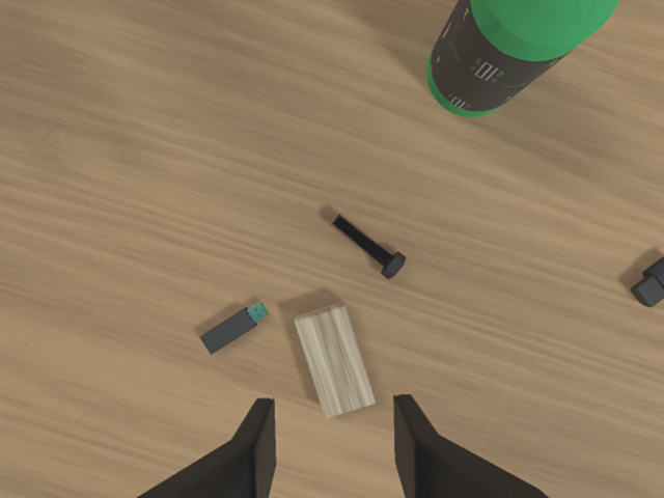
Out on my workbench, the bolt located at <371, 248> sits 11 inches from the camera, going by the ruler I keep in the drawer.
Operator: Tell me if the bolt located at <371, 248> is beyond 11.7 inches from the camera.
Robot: no
